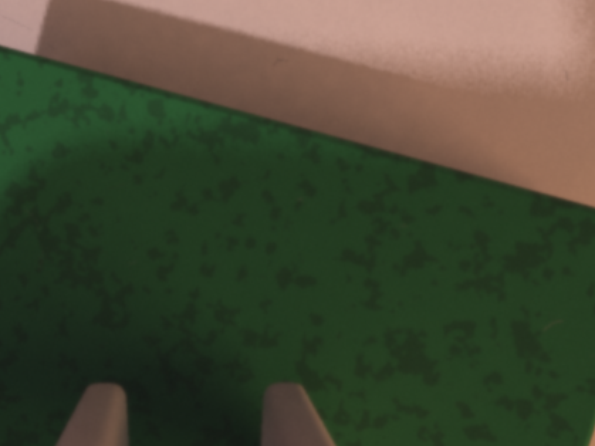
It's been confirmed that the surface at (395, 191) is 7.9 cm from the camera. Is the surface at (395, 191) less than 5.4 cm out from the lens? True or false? False.
